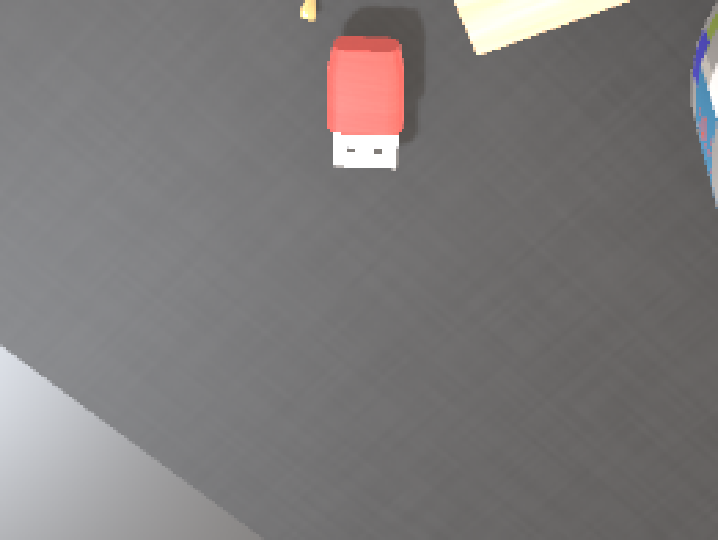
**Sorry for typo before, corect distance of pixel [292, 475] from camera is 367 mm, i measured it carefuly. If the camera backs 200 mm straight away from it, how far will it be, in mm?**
It works out to 567 mm.

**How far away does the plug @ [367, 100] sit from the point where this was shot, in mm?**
That's 303 mm.

